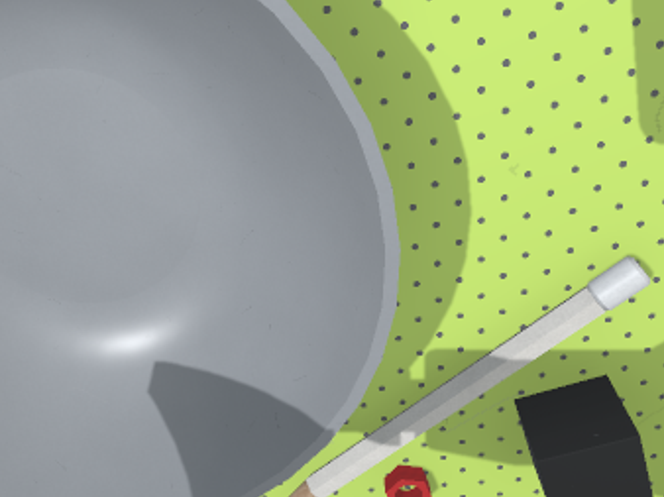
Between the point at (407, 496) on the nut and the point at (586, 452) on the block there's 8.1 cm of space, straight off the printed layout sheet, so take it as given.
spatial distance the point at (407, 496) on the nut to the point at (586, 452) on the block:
8.1 cm
